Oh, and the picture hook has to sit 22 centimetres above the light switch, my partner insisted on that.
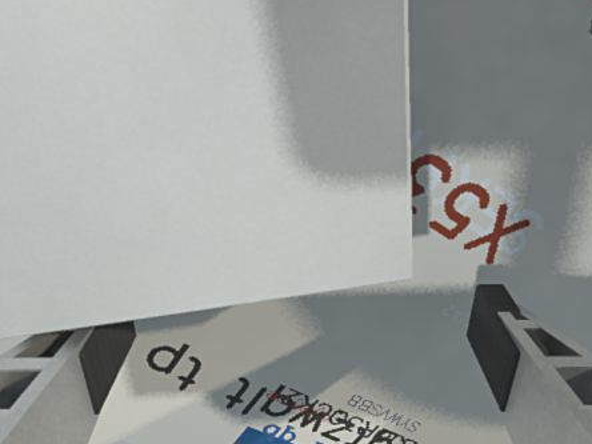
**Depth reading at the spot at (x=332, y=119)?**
7.8 centimetres

